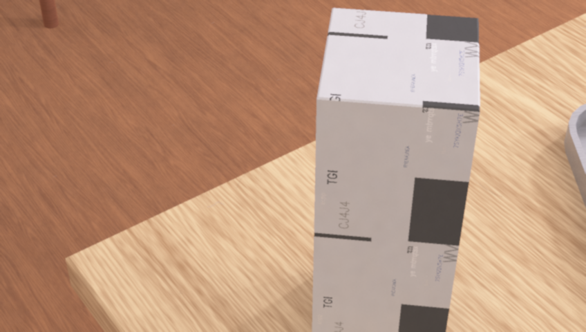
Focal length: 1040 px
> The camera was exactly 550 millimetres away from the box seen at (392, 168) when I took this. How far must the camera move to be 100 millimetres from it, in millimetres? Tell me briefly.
That comes to 450 millimetres.
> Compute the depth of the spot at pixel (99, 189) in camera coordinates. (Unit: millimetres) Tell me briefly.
Depth: 1880 millimetres.
